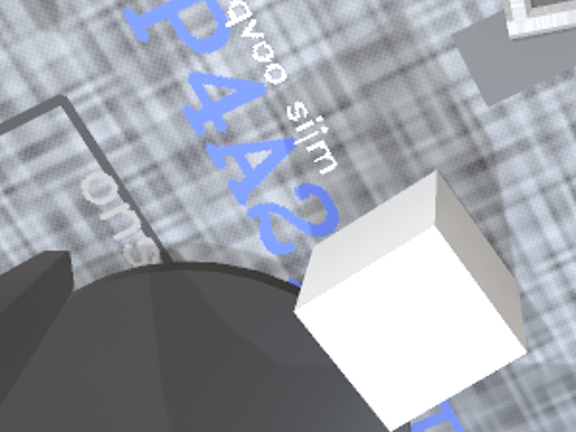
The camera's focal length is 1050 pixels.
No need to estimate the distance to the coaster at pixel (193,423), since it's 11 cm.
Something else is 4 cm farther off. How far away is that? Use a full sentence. That comes to 15 cm.
